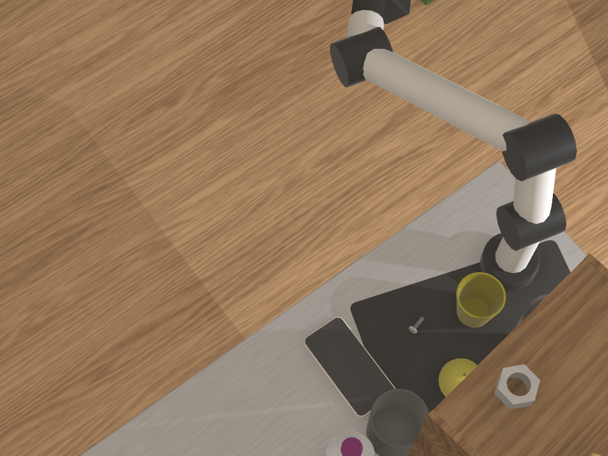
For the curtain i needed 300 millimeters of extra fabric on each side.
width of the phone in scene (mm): 75
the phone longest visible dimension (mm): 144
